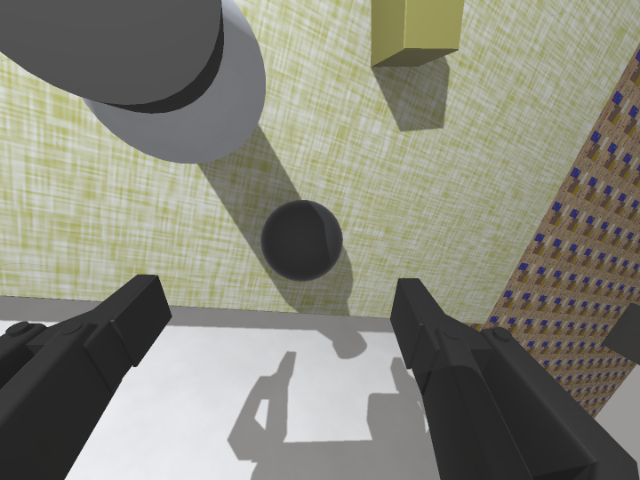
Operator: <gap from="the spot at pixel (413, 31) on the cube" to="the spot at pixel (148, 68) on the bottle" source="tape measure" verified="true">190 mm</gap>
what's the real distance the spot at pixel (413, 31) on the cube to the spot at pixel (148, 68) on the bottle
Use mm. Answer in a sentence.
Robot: The distance from the spot at pixel (413, 31) on the cube to the spot at pixel (148, 68) on the bottle is 190 mm.
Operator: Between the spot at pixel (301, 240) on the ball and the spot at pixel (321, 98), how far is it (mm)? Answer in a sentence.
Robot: The 3D distance between the spot at pixel (301, 240) on the ball and the spot at pixel (321, 98) comes to 119 mm.
